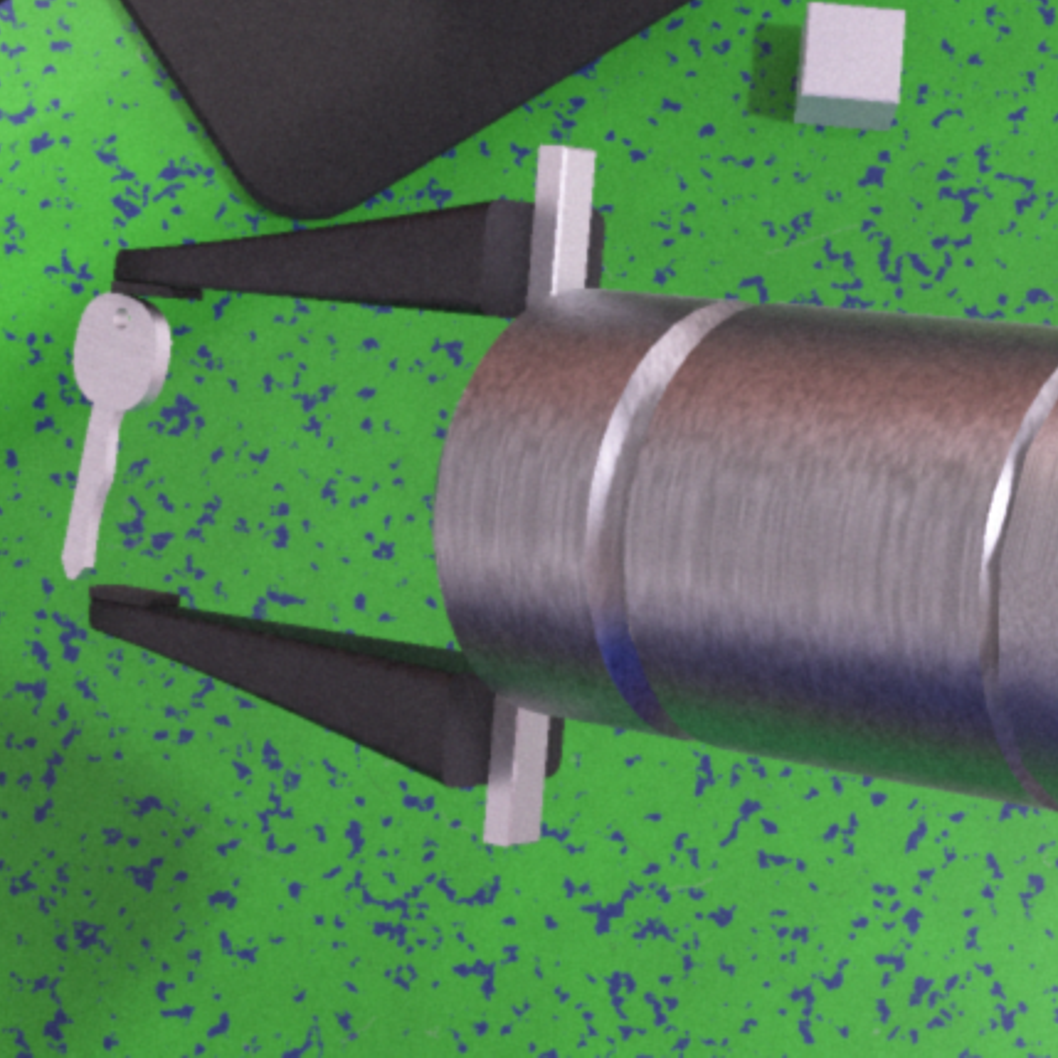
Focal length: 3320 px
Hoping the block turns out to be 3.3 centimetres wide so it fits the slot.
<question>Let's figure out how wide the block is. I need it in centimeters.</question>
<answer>2.9 centimetres</answer>
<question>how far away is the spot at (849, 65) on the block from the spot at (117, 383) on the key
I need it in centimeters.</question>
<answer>42.6 centimetres</answer>
